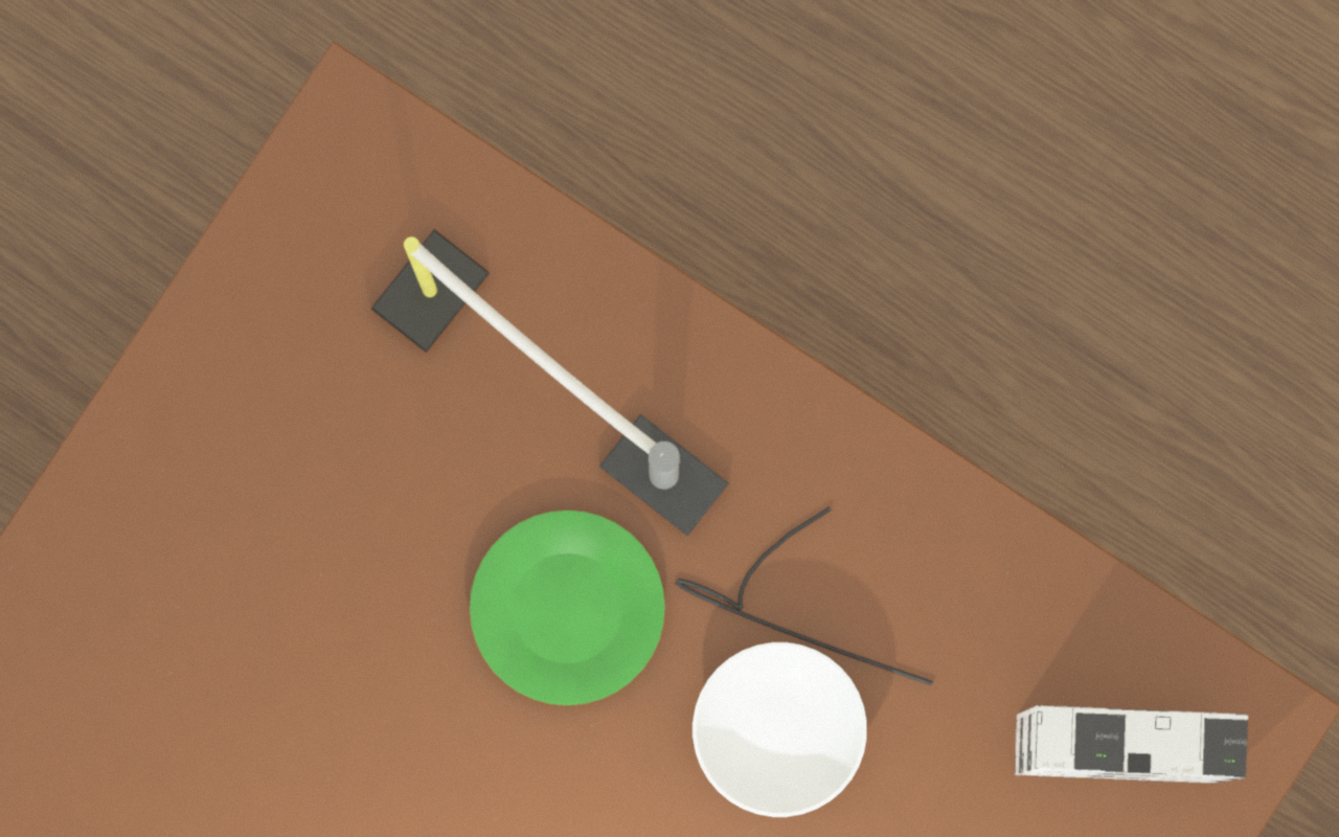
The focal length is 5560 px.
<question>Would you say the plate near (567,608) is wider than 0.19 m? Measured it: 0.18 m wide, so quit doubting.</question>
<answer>no</answer>
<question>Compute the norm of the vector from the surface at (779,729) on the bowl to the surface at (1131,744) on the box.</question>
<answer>0.41 m</answer>
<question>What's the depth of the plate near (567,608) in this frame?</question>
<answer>5.18 m from the camera.</answer>
